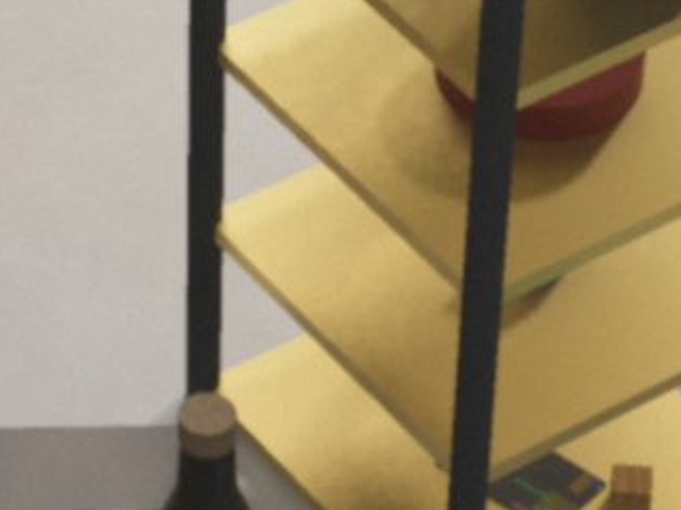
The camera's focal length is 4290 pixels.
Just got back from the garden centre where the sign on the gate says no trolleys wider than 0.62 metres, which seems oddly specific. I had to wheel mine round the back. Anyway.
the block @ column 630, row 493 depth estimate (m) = 2.41
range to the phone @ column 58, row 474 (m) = 2.44
